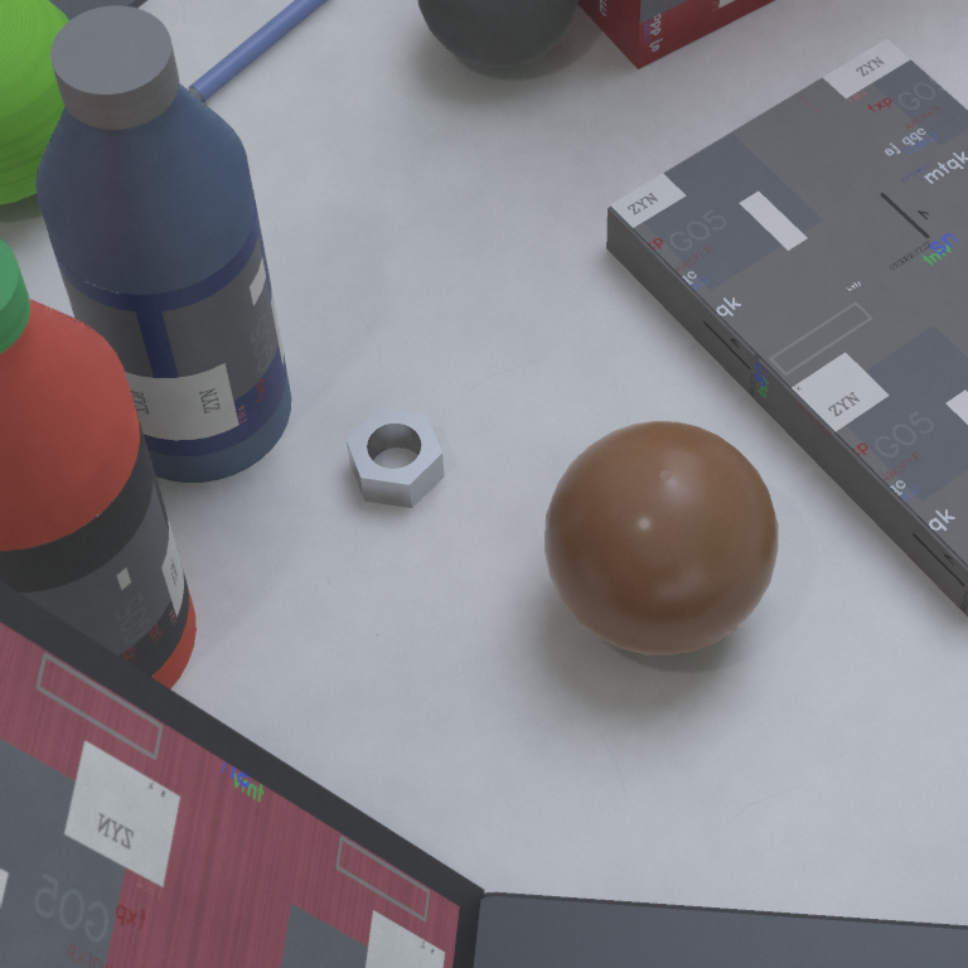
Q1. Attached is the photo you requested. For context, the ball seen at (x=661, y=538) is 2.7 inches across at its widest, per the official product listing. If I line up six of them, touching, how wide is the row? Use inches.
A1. 16.2 inches

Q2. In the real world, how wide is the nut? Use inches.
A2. 1.1 inches

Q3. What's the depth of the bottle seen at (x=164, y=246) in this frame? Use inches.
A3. 24.1 inches

